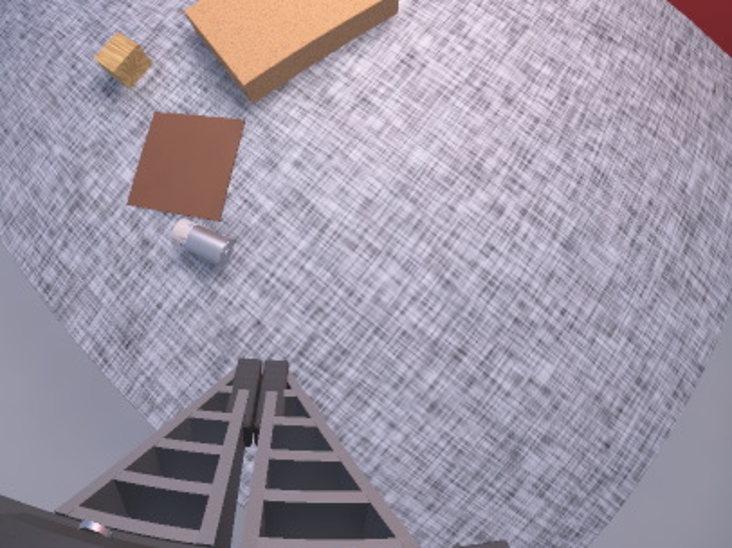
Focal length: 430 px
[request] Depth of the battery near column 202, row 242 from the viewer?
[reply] 34 centimeters
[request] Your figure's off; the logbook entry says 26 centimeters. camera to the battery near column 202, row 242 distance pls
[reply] 26 centimeters
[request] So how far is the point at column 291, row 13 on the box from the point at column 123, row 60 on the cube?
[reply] 14 centimeters
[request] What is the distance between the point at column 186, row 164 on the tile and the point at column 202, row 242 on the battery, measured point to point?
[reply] 7 centimeters
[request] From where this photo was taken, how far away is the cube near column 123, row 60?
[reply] 26 centimeters
